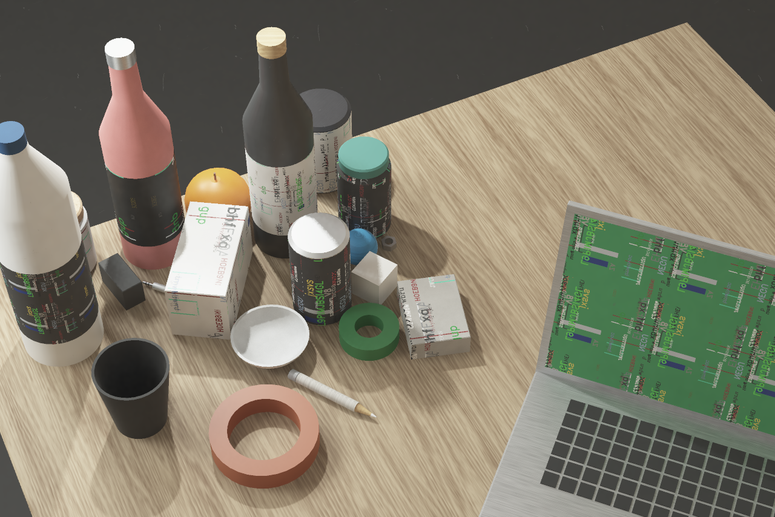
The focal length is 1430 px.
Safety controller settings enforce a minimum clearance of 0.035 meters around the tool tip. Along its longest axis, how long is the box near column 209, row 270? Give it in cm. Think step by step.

Depth ≈ 159.6 cm
Opposite edges: (193, 335), (224, 204)
Apparent span = √((224 − 193)² + (335 − 204)²) = 135 px
Actual span = depth × apparent span ÷ focal length = 159.6 × 135 ÷ 1430 = 15.1 cm
